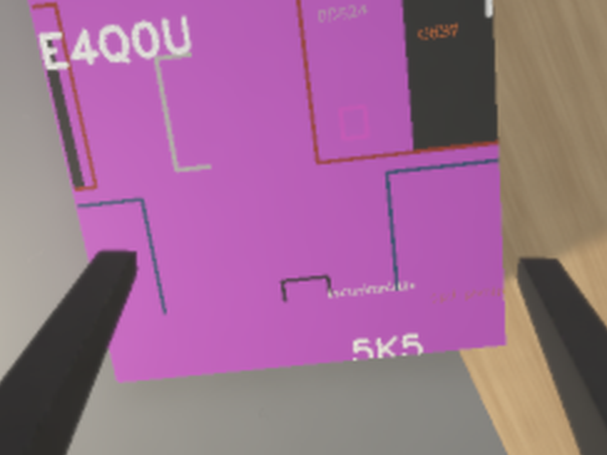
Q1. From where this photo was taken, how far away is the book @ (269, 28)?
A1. approximately 23.2 cm

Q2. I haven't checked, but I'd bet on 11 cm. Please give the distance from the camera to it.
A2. approximately 23.2 cm

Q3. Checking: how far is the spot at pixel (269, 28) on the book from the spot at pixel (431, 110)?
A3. approximately 5.1 cm

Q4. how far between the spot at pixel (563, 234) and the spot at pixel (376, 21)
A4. approximately 10.8 cm

